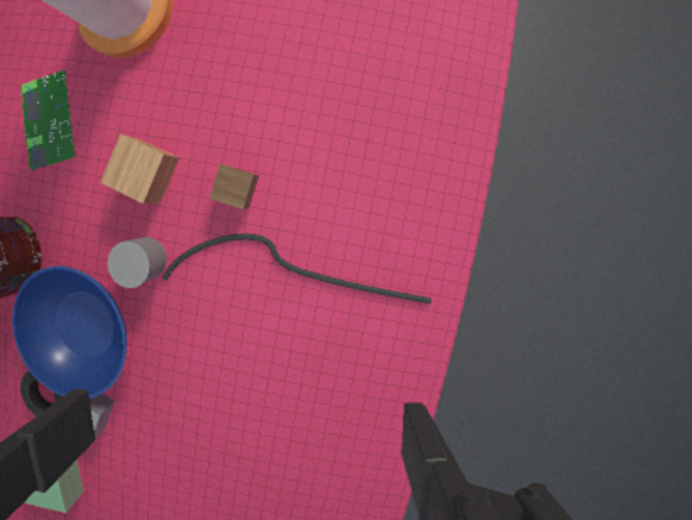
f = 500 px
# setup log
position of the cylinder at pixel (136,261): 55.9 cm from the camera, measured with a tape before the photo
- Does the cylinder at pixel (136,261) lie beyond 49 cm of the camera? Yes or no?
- yes
